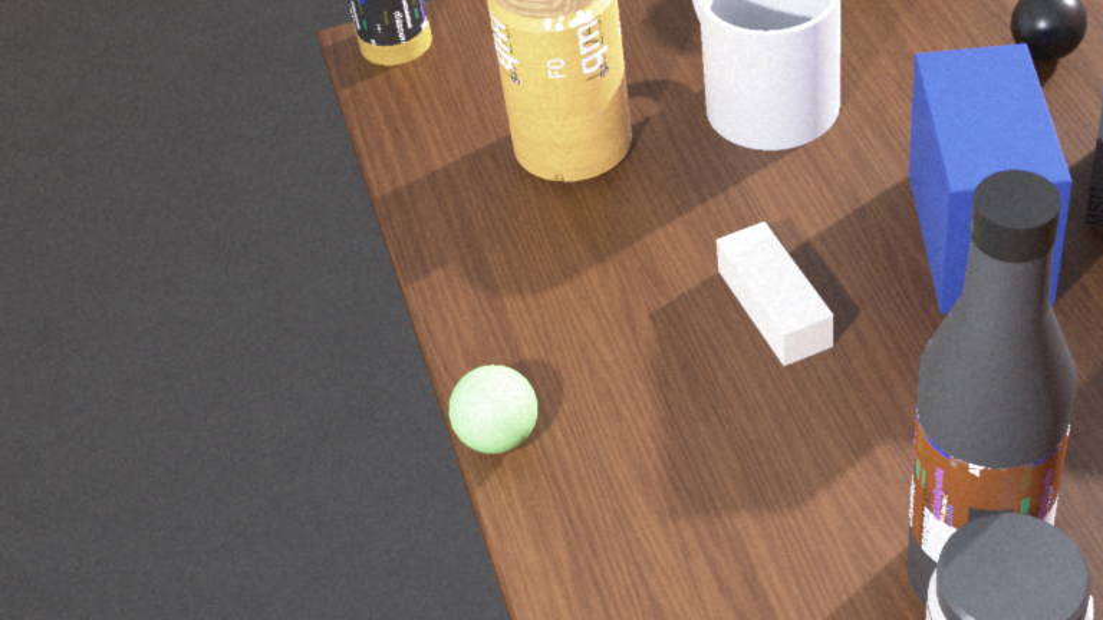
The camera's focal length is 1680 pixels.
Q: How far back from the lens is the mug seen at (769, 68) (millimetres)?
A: I'd estimate 915mm.
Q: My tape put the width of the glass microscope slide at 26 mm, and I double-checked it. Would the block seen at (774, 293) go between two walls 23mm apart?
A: no
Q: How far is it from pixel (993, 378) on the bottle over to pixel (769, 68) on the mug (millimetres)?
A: It comes to 333mm.
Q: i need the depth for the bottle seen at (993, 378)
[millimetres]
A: About 623mm.
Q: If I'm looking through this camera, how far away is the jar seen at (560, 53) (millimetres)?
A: Roughly 881mm from the viewpoint.
